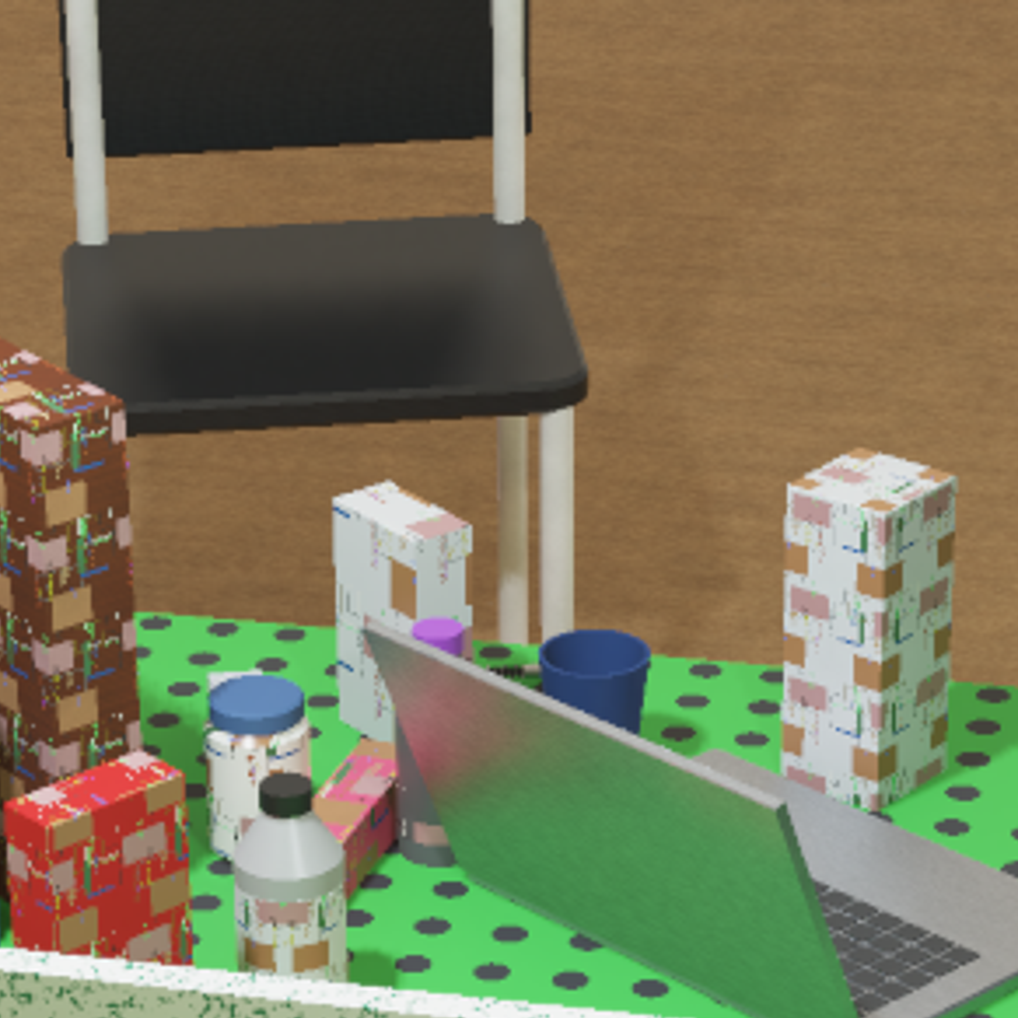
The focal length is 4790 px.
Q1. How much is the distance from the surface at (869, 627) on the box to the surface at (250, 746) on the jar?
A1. Roughly 1.2 feet

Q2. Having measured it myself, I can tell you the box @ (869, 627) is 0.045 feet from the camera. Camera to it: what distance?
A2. That 0.045 feet doesn't fit this picture. I'd estimate 9.3 feet.

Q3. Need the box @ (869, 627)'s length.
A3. Roughly 0.7 feet

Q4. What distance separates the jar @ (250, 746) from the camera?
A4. Roughly 9.2 feet

